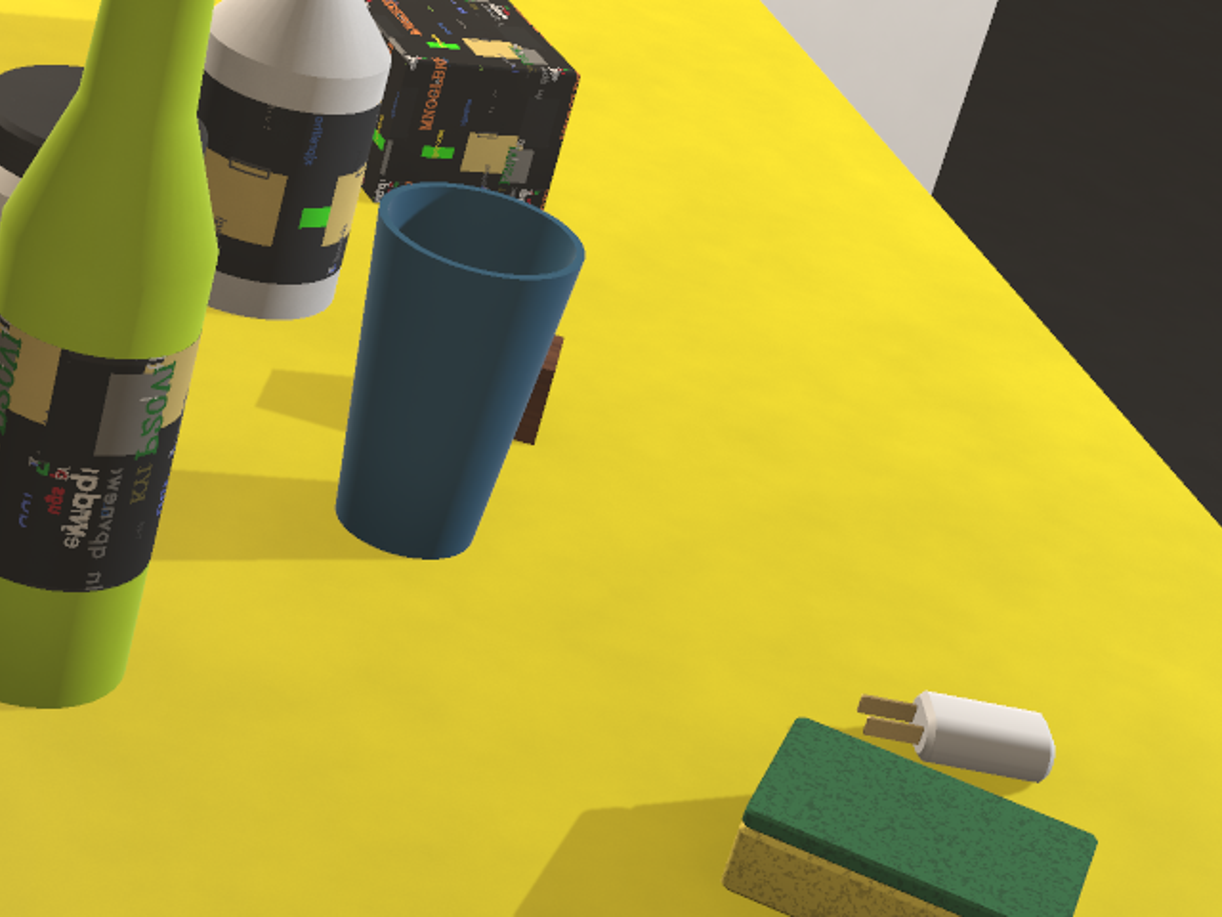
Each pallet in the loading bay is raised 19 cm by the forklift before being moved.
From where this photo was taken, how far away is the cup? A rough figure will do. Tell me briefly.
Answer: 95 cm, roughly.
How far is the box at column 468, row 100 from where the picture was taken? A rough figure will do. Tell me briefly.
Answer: 123 cm from the camera.
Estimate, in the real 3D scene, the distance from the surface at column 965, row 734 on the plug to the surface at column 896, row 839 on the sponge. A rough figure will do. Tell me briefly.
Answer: That's roughly 10 cm.
